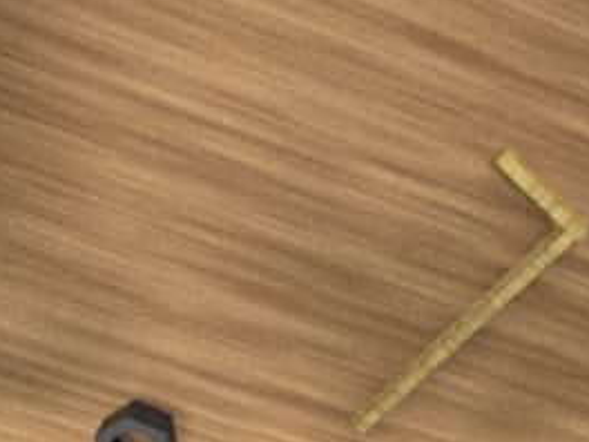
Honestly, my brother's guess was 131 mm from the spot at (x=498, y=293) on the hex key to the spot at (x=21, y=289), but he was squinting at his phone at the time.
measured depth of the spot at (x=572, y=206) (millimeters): 117
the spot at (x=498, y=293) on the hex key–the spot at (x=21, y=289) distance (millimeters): 80
